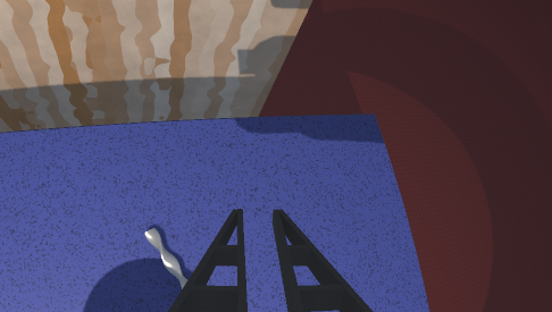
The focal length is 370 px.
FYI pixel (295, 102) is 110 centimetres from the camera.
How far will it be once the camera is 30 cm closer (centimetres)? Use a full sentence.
Going by the figure you gave, it's 80 cm.

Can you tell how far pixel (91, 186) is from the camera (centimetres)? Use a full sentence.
The depth of pixel (91, 186) is 20.4 cm.

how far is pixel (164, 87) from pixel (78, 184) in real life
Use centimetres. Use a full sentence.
In the real scene, pixel (78, 184) and pixel (164, 87) are separated by 30.6 cm, point to point.

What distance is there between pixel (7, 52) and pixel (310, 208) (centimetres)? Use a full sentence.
The vector from pixel (7, 52) to pixel (310, 208) has a length of 37.6 cm.

